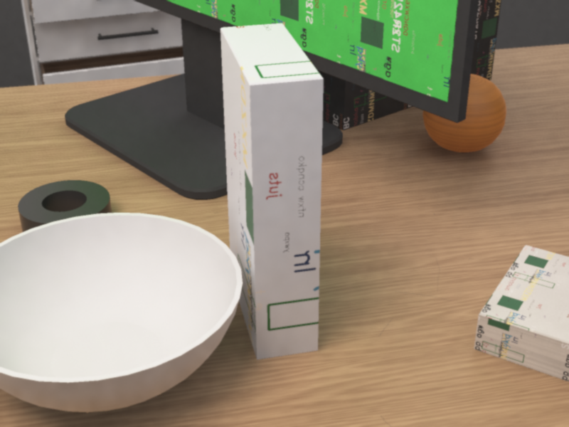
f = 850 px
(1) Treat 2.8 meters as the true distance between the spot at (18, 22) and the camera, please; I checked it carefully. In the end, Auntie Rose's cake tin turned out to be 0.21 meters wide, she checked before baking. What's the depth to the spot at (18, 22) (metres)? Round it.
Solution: 2.8
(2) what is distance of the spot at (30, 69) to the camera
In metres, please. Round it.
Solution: 2.42
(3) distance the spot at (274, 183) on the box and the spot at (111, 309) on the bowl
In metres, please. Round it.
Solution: 0.12
